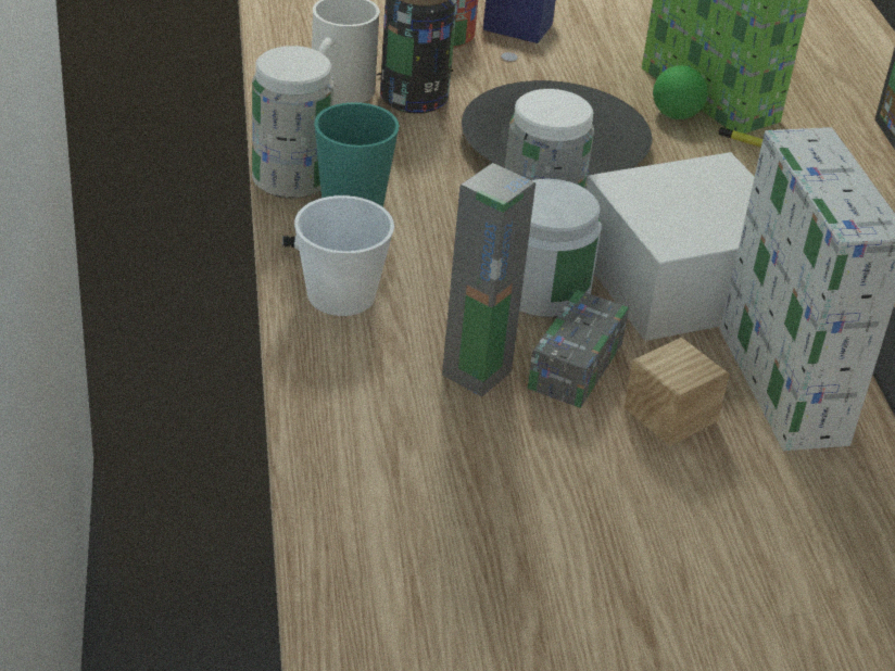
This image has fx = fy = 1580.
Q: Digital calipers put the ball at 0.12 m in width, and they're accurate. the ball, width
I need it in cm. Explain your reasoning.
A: Physical span ~ 12.0 cm (your figure)
There's nothing to calculate: the width is 12.0 cm.
